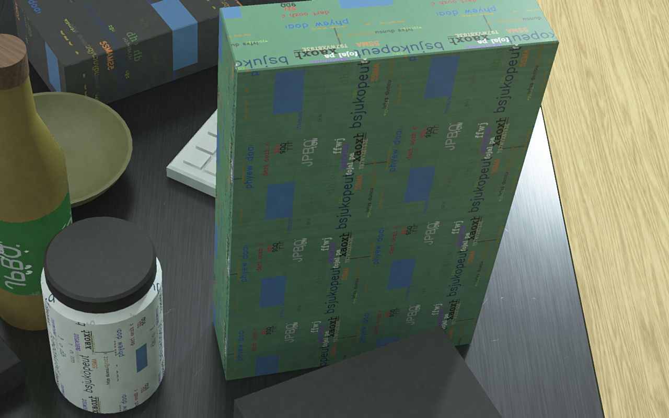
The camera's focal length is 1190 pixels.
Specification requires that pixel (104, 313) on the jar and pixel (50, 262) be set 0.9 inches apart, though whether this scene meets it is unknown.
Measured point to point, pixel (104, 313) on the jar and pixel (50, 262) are 1.8 inches apart.
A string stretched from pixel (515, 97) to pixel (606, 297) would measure 54.1 inches.
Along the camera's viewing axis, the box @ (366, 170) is 27.4 inches out.
